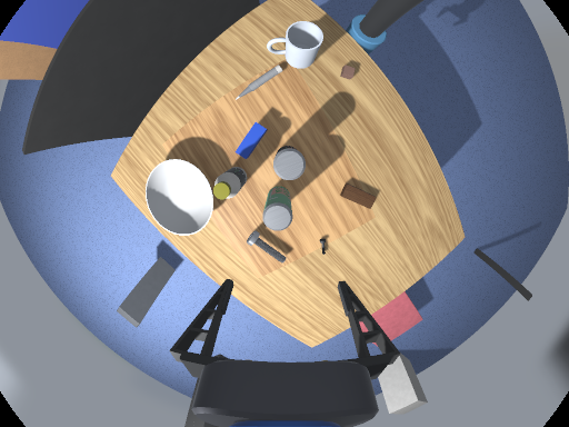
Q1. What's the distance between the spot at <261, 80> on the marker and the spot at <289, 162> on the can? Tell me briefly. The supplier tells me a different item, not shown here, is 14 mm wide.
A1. 212 mm

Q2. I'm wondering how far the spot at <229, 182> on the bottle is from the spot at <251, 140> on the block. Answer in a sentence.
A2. They're about 107 mm apart.

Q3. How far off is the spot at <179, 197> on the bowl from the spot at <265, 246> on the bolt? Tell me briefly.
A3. About 250 mm.

